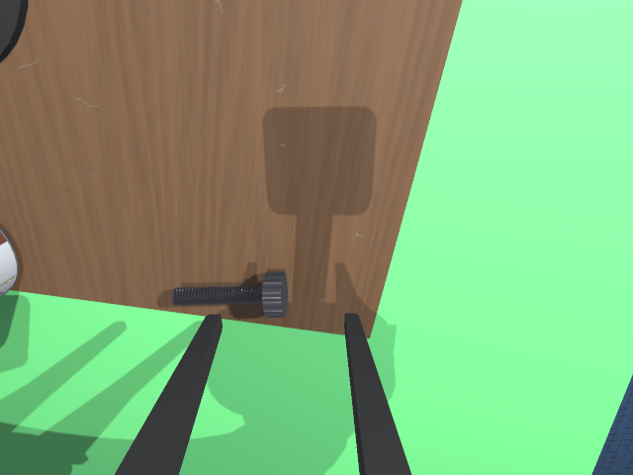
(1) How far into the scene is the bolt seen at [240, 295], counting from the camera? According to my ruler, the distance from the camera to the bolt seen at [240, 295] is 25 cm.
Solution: It's 25 cm away.
